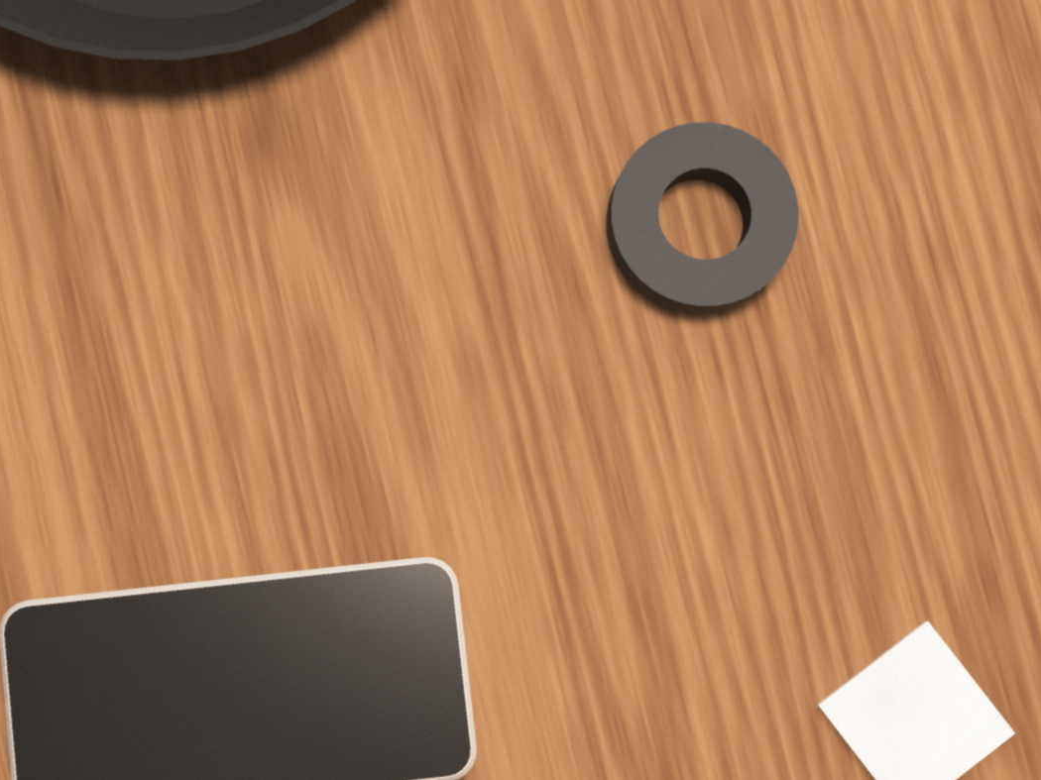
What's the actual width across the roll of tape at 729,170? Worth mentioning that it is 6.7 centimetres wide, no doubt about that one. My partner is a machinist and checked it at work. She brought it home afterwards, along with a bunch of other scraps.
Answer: 6.7 centimetres
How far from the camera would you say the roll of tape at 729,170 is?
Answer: 70.3 centimetres
